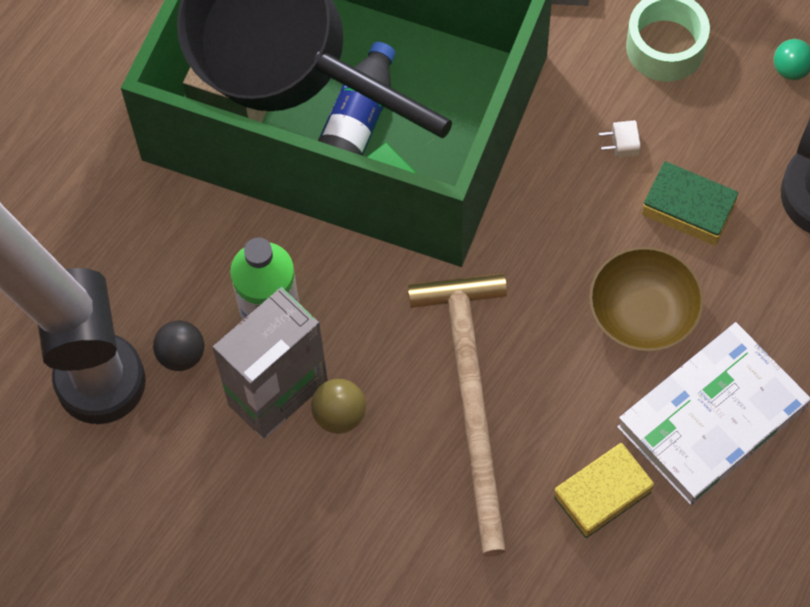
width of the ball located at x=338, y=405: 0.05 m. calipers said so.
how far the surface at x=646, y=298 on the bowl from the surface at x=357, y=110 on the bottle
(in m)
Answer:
Straight line: 0.34 m.
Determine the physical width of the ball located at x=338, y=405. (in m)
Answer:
0.05 m
